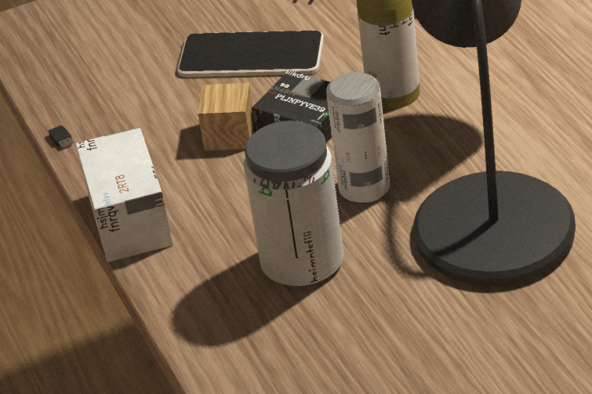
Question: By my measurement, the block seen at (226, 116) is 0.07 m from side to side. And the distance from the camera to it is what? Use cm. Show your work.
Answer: True size ≈ 7.0 cm (as stated)
Edge pixels: (198, 118), (252, 115)
Size in the image = √((252 − 198)² + (118 − 115)²) = 54 px
Focal length ≈ 1750 px
Depth = focal length × true size / size in the image = 1750 × 7.0 / 54 = 226.9 cm
